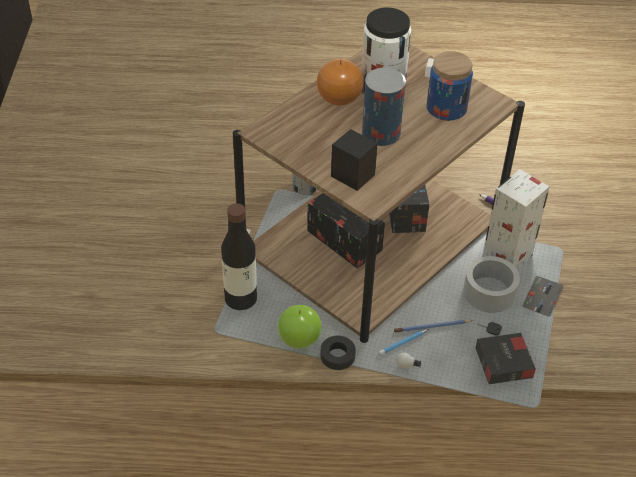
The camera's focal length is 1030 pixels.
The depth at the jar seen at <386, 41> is 1.74 m.
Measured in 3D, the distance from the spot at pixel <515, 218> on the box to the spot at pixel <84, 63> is 1.11 m.
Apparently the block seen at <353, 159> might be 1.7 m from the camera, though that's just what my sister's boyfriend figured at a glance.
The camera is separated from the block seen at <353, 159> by 1.64 m.
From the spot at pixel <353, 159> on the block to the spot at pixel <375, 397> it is 1.39 m.
